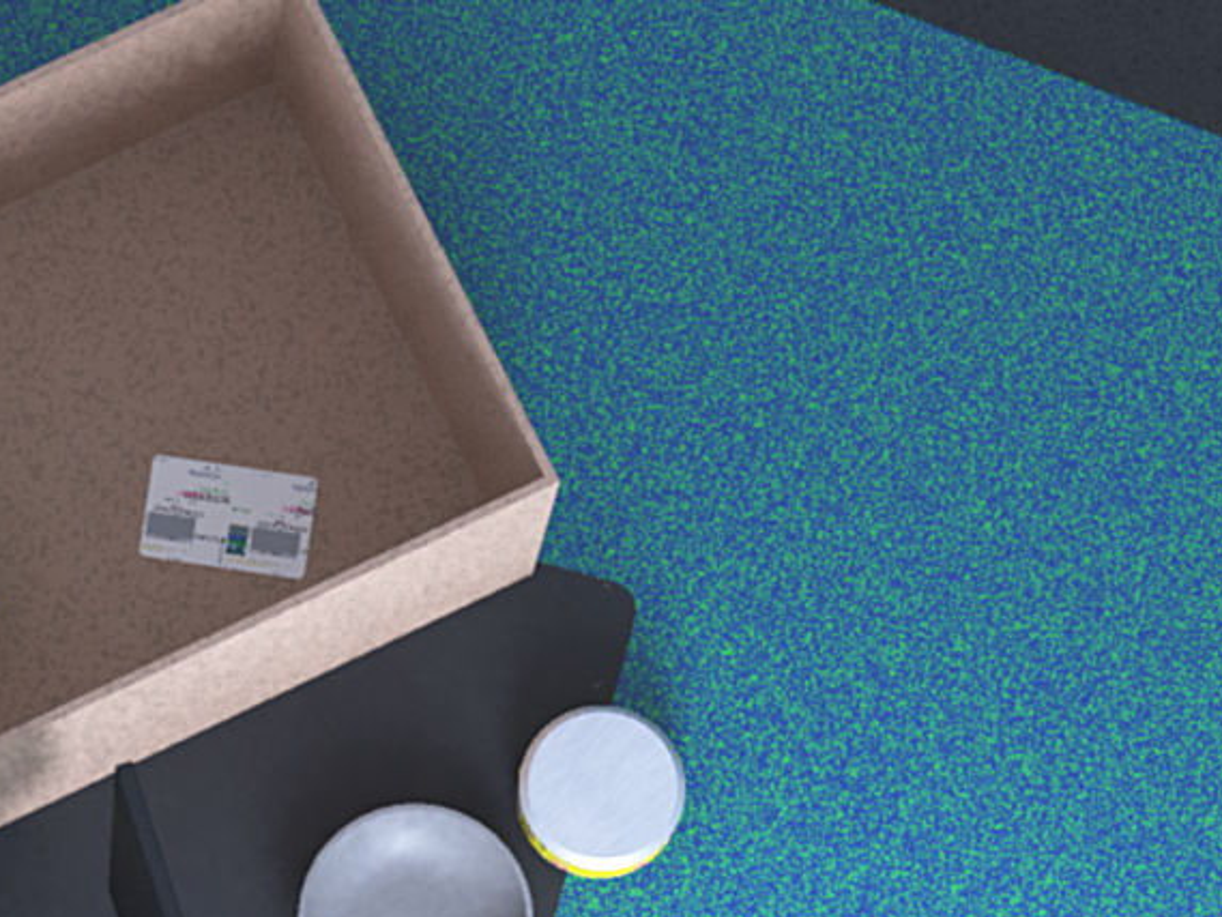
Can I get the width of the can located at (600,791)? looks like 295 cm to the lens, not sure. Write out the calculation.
Depth ~ 410.4 cm
Opposite edges: (525, 762), (675, 821)
Size in the image = sqrt((675 - 525)**2 + (821 - 762)**2) = 161 px
Focal length ~ 8020 px
Real size = depth * size in the image / focal length = 410.4 * 161 / 8020 = 8.2 cm
